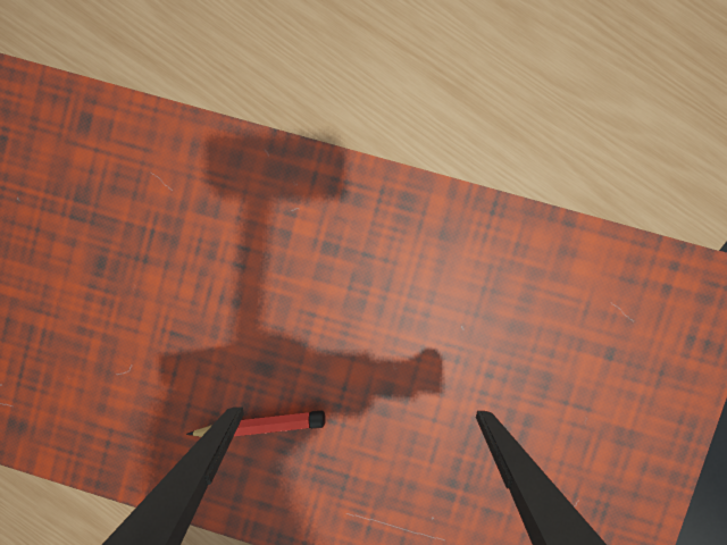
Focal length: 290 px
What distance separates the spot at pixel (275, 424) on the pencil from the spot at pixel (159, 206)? It comes to 15.4 cm.
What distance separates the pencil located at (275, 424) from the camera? It's roughly 17.5 cm from the lens.
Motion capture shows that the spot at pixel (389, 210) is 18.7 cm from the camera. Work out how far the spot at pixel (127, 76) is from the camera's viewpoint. The depth is 19.1 cm.
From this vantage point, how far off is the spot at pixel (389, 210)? The camera is 18.7 cm from the spot at pixel (389, 210).
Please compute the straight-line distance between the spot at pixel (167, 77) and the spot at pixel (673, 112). 32.3 cm
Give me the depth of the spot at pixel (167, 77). Depth: 19 cm.
